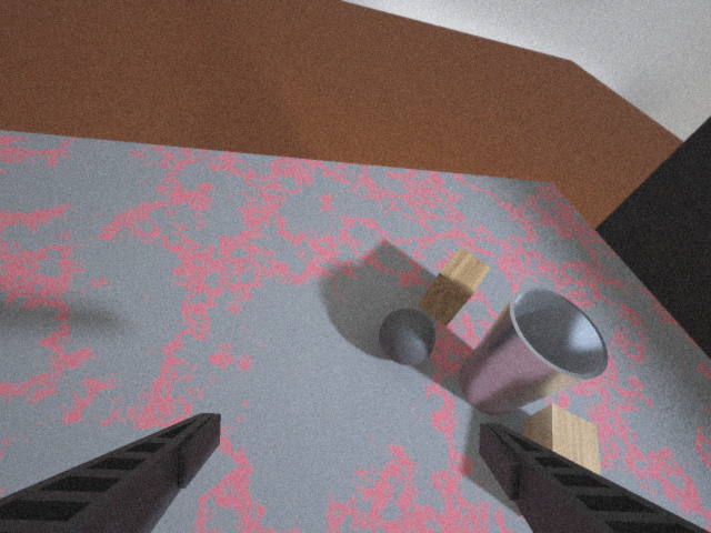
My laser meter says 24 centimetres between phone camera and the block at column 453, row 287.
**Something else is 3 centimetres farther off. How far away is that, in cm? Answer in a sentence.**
That comes to 27 centimetres.

